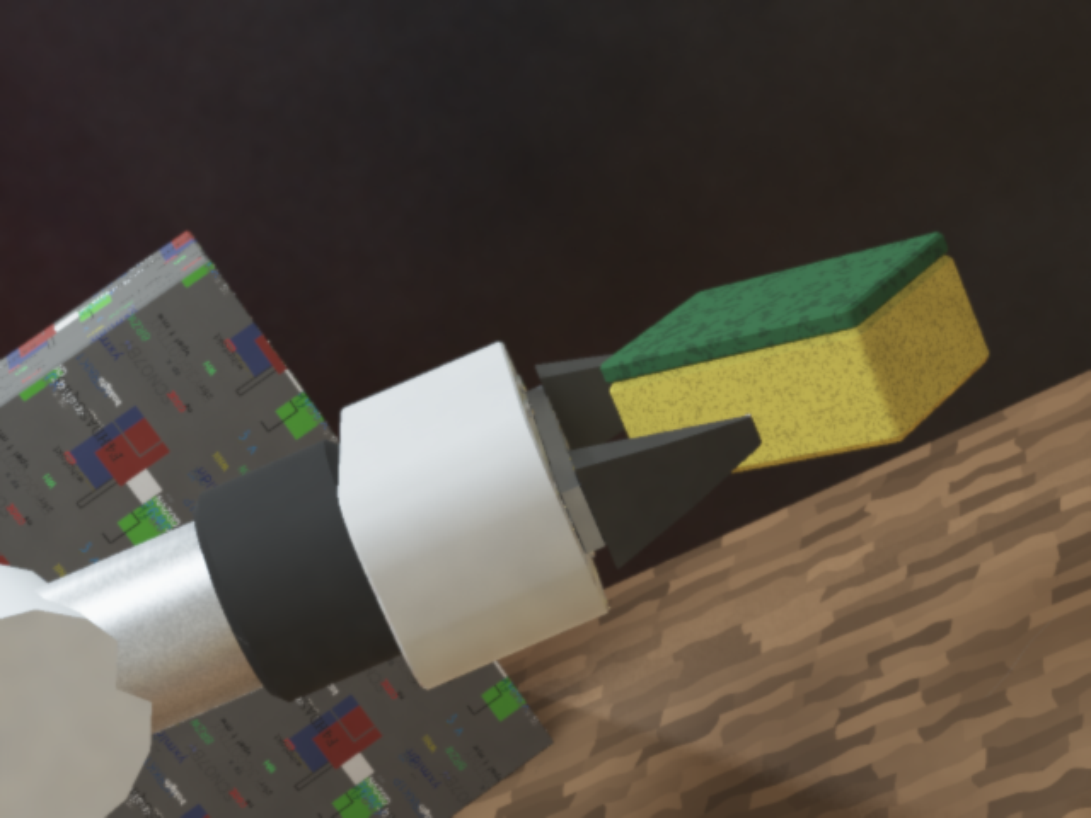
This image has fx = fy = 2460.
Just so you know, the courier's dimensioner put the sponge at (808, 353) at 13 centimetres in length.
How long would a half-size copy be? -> 6.5 centimetres.
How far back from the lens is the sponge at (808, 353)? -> 83.1 centimetres.
